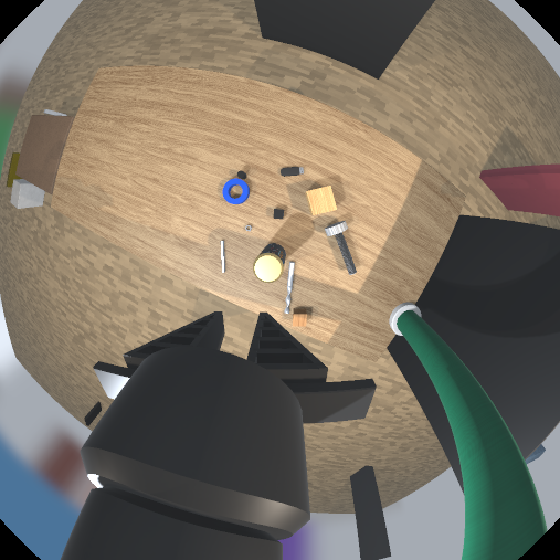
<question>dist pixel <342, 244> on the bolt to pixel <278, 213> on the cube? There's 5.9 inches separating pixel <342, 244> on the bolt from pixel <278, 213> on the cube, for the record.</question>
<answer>5.9 inches</answer>
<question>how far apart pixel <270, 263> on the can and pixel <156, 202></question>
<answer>13.9 inches</answer>
